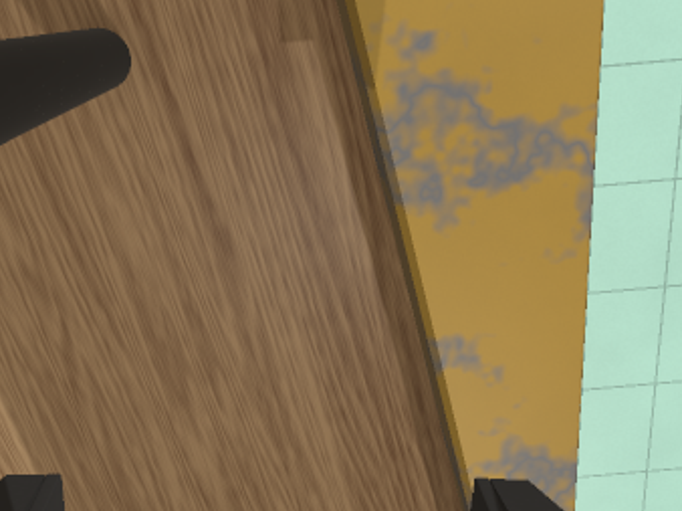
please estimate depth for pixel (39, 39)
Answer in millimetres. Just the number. 684
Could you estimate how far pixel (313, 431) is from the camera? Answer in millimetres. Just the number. 1238
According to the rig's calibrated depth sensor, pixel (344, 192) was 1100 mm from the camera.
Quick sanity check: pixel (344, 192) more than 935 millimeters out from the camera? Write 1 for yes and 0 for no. 1
